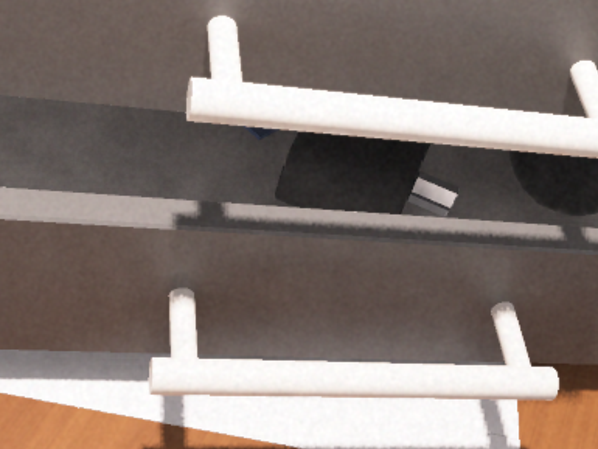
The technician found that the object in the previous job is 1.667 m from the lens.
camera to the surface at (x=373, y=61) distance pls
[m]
About 0.305 m
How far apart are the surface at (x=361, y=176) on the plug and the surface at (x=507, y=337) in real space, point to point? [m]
About 0.083 m
